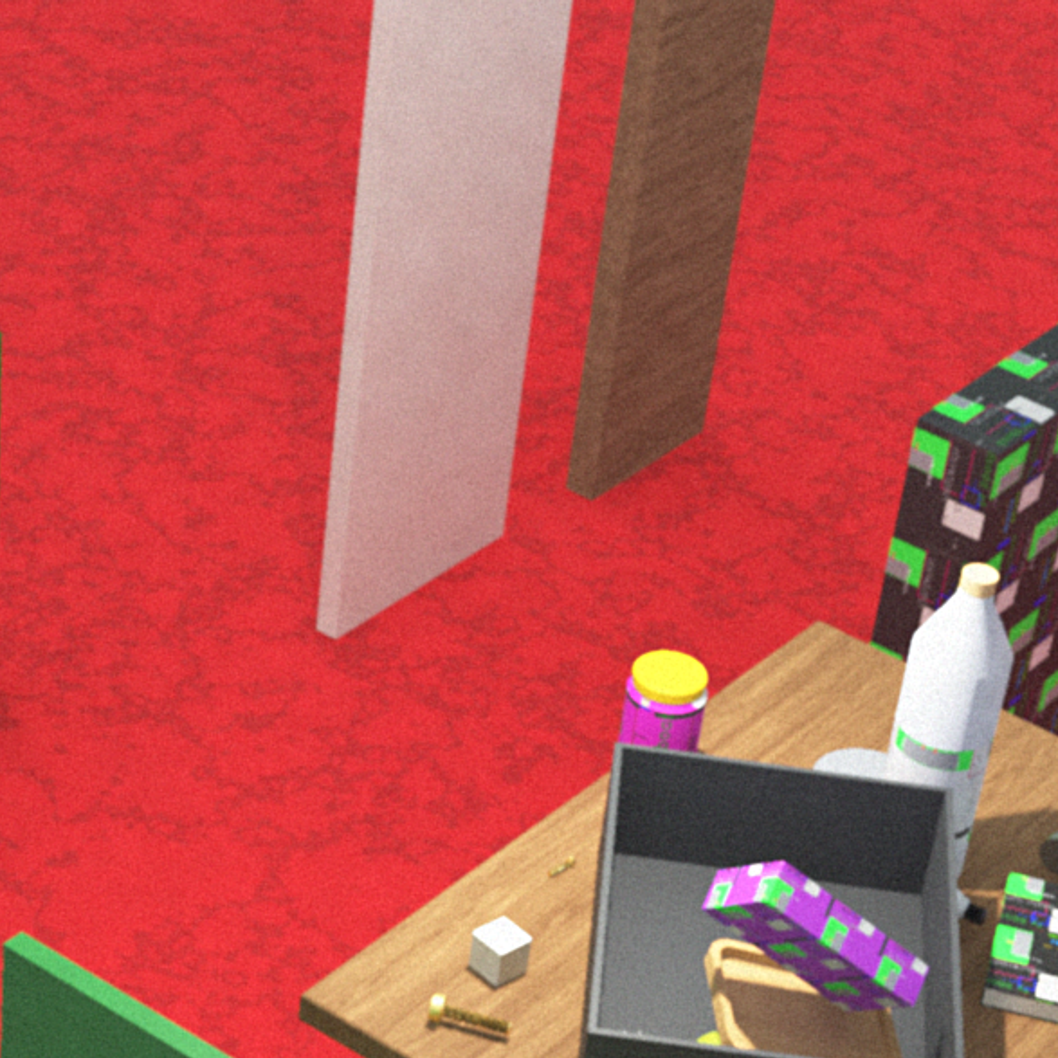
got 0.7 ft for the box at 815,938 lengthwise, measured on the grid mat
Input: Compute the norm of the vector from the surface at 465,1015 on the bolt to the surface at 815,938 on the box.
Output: Roughly 1.2 ft.
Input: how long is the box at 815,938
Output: 0.7 ft.
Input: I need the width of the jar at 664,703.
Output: Roughly 0.3 ft.
